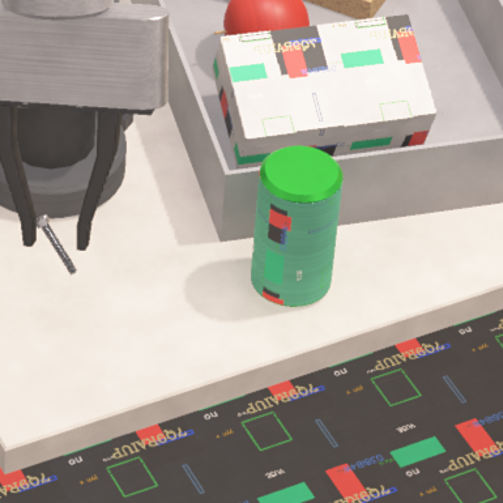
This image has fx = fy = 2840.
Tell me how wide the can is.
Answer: 7 centimeters
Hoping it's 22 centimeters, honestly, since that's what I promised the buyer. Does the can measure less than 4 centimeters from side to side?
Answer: no
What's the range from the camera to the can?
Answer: Estimated at 223 centimeters.
